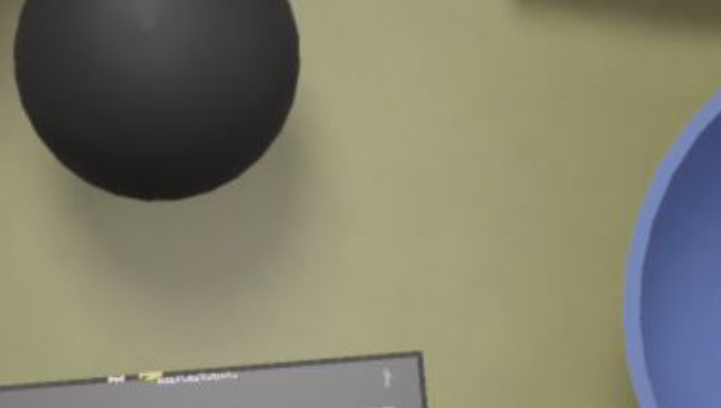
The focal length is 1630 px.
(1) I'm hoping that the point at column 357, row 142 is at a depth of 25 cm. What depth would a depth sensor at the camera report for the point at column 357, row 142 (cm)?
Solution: Approximately 33.5cm.
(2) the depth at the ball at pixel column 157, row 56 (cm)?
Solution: Maybe 28.1cm.
